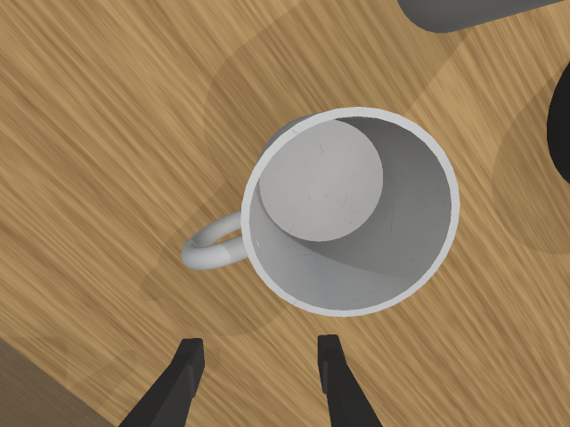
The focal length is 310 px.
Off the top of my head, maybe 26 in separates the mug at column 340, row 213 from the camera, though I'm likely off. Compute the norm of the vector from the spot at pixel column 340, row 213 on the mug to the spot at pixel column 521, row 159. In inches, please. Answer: 4.5
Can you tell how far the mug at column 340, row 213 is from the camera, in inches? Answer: 7.4
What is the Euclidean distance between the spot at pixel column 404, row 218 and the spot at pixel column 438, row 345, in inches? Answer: 5.1
